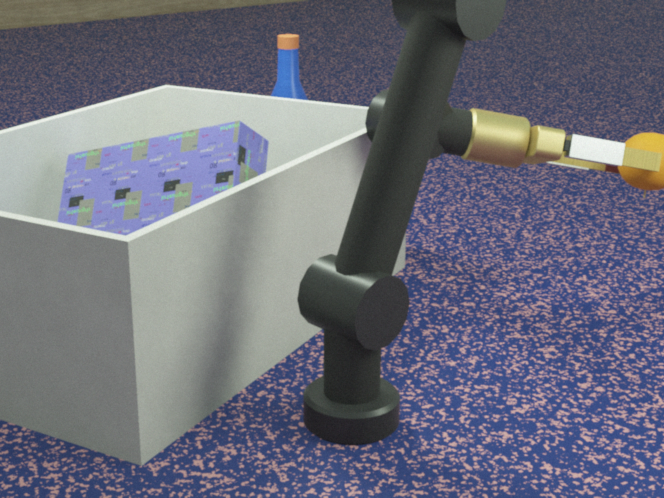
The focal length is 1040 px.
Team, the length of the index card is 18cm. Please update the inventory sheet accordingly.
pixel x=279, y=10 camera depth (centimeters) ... 430
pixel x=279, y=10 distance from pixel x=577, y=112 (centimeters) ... 214
